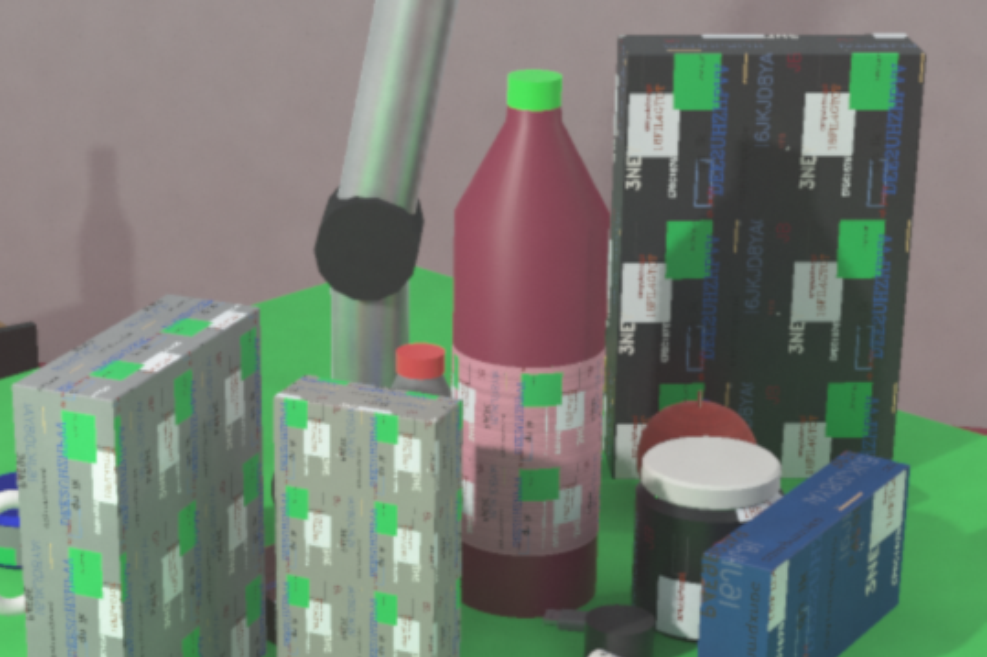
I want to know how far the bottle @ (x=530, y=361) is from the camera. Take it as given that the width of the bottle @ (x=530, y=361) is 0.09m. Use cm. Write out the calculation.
Physical size ≈ 9.0 cm (as stated)
Opposite edges: (453, 341), (605, 346)
Size in the image = √((605 - 453)² + (346 - 341)²) = 152 px
Focal length ≈ 2450 px
Distance = focal length · physical size / size in the image = 2450 · 9.0 / 152 = 145.1 cm
